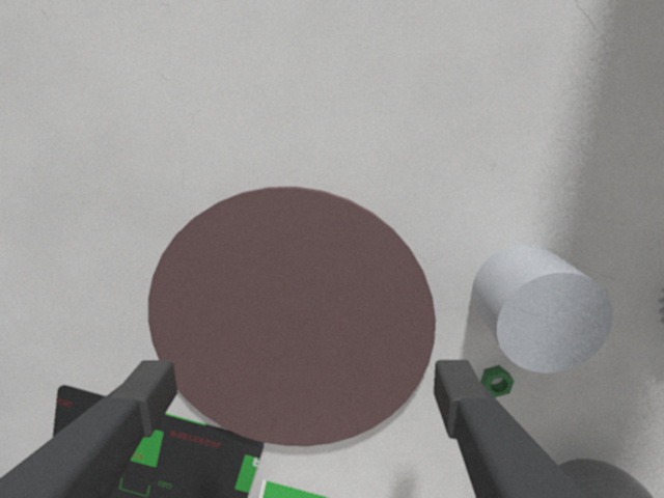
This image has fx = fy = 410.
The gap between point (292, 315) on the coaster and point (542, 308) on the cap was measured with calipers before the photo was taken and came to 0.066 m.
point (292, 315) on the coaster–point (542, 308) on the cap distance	0.066 m
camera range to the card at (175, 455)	0.143 m
